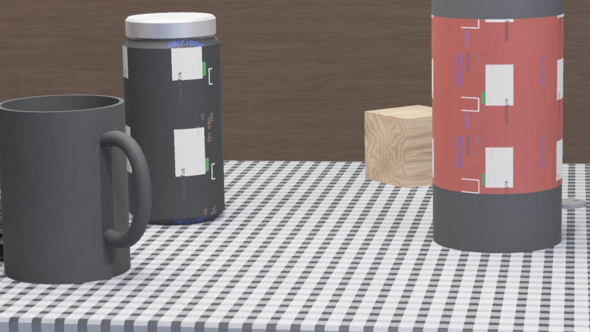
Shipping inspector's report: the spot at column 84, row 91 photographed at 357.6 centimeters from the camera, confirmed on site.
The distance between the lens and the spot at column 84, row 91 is 357.6 centimeters.
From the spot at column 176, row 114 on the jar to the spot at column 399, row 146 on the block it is 18.9 centimeters.
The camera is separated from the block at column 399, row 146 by 111.8 centimeters.
